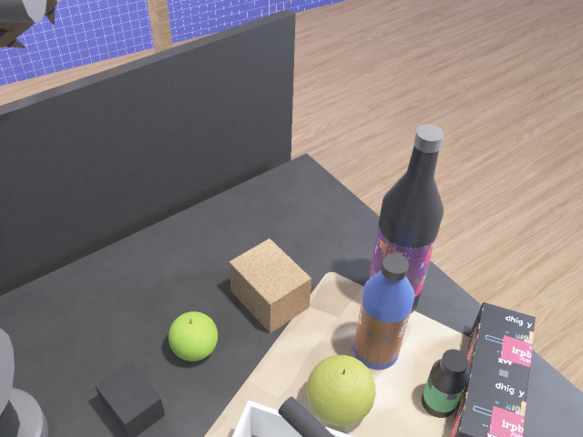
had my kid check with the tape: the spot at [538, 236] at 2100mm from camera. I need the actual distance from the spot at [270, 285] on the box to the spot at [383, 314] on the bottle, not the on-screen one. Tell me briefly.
168mm
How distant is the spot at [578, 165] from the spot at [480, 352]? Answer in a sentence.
I get 1845mm.
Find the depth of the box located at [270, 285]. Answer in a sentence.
It's 828mm away.
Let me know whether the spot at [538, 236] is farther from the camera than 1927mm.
yep
